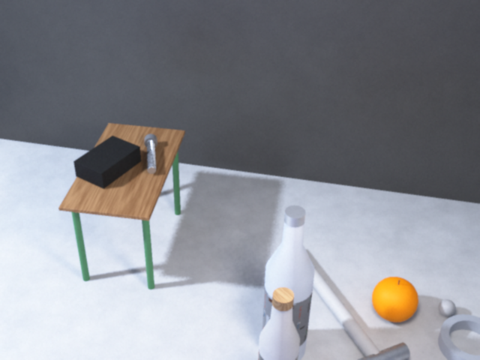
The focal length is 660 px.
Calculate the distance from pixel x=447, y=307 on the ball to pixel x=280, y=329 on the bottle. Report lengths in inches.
15.6 inches
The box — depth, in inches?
46.2 inches
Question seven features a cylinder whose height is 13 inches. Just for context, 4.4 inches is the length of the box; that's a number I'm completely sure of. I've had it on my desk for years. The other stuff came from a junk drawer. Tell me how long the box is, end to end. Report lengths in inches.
4.4 inches
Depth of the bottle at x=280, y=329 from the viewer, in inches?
37.1 inches
